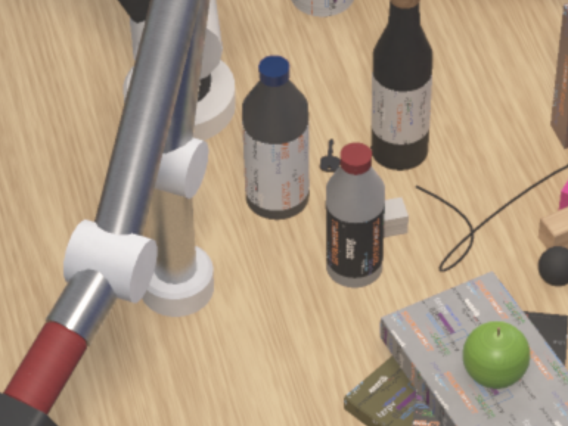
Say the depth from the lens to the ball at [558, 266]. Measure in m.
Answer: 2.13 m
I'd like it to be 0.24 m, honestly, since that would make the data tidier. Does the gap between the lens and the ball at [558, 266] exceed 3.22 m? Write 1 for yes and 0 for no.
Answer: 0
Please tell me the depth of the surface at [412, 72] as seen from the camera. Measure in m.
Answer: 2.16 m
